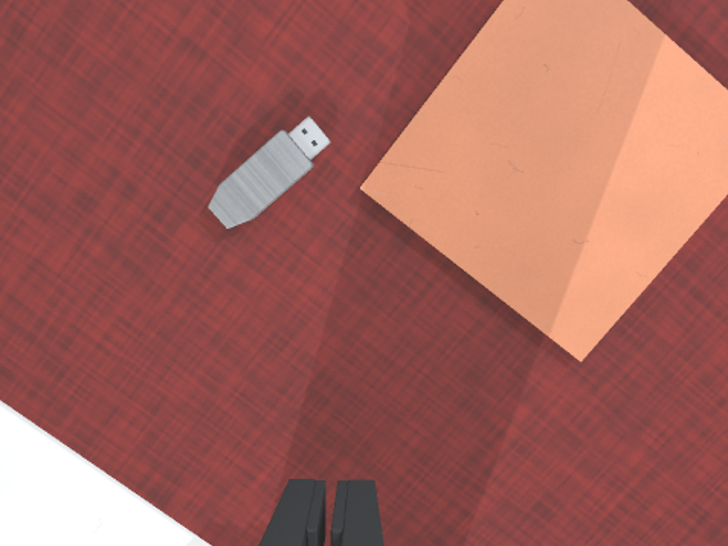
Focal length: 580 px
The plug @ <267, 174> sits 0.143 m from the camera.
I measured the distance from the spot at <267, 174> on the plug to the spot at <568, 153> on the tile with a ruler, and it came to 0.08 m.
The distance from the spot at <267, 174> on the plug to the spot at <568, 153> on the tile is 0.08 m.
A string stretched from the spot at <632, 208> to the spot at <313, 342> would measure 0.096 m.
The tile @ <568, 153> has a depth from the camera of 0.153 m.
